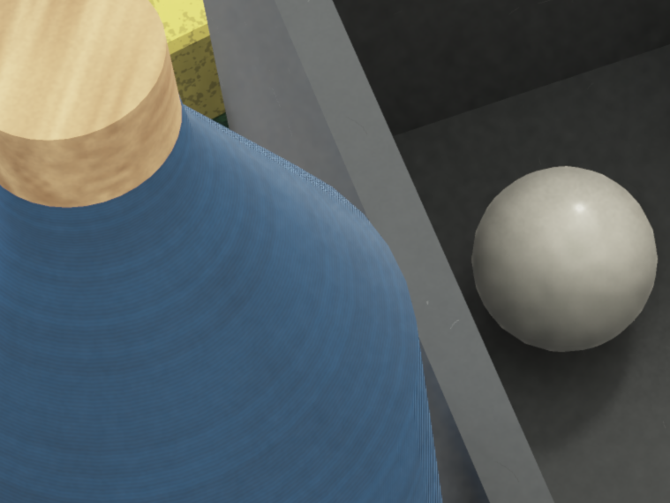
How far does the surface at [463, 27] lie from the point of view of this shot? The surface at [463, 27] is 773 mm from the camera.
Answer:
773 mm
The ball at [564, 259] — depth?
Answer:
Around 727 mm
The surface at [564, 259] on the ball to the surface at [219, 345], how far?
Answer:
Around 262 mm
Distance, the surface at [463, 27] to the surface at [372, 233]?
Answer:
Around 263 mm
